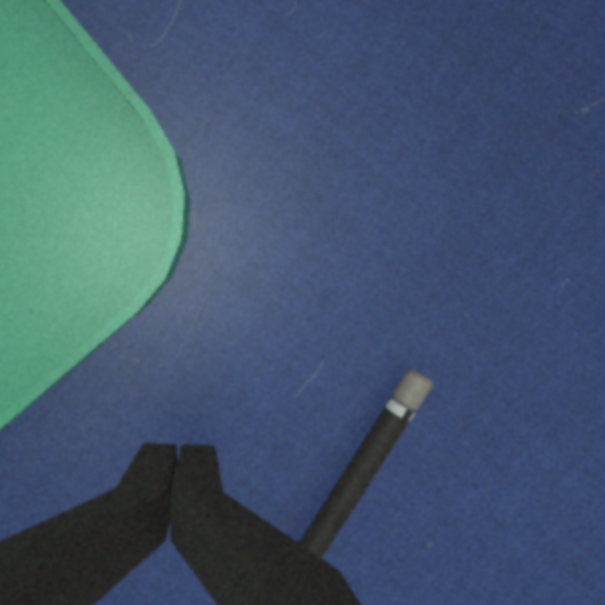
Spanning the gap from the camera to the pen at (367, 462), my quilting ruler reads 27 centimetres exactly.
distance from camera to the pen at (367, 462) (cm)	27
